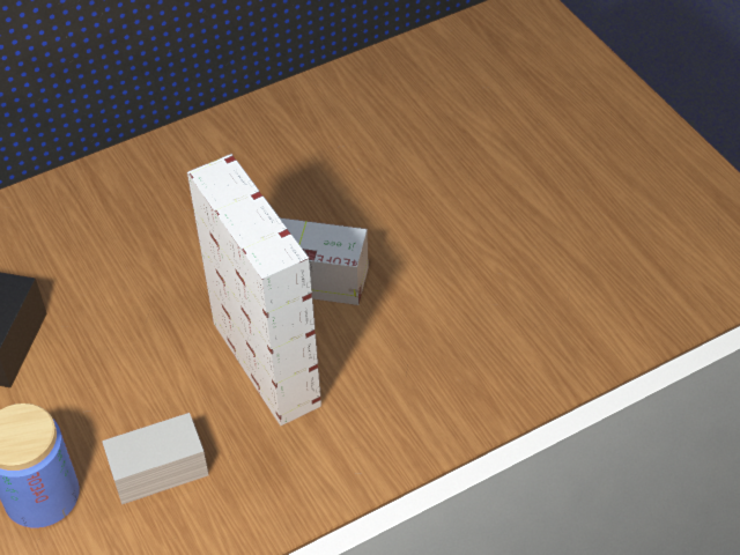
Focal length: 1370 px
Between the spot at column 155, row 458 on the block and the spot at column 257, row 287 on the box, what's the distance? 25cm.
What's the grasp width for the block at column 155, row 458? 10cm.
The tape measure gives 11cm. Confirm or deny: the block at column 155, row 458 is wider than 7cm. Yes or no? Yes.
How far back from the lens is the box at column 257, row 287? 156cm.
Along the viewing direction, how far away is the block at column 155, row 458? 166cm.
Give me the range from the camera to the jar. 157cm.
